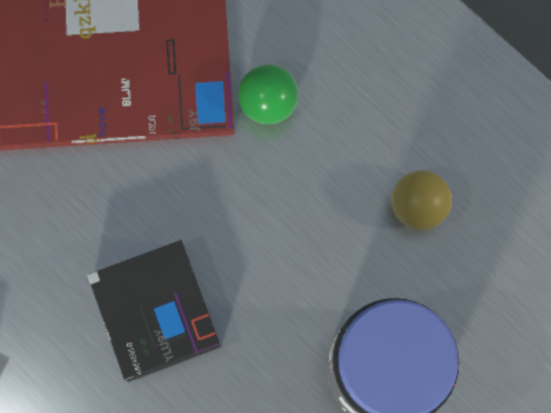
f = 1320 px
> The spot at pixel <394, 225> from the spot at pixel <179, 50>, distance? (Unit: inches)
8
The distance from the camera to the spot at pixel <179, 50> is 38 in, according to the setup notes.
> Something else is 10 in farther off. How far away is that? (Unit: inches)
48
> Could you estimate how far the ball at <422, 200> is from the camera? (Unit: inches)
36.3
